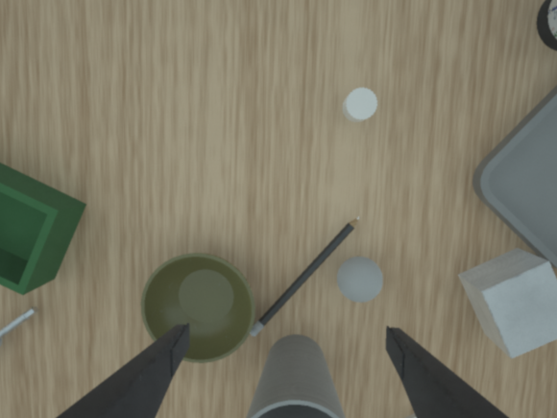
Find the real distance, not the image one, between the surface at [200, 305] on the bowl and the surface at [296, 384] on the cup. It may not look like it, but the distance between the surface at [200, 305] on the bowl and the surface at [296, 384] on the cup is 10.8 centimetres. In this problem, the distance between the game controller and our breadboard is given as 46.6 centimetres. 10.8 centimetres
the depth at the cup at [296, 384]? Approximately 22.1 centimetres
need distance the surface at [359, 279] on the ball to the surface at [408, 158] Approximately 9.8 centimetres
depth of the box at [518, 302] Approximately 24.9 centimetres
